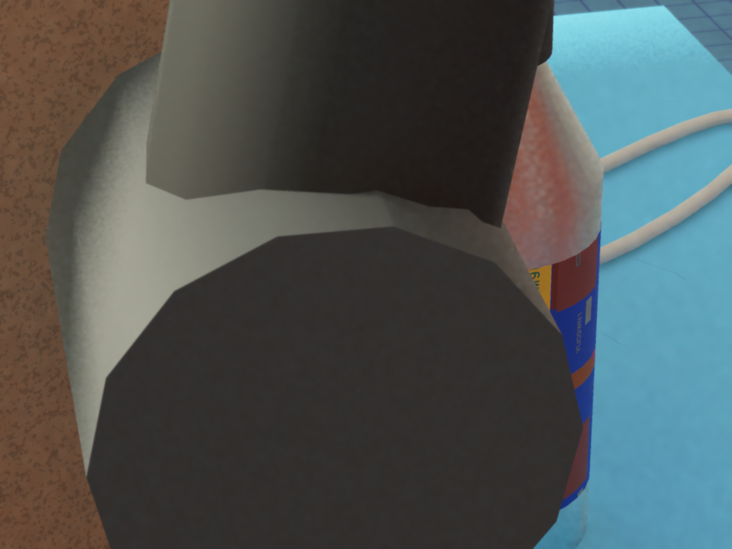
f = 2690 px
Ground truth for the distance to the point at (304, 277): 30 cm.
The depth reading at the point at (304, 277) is 30 cm.
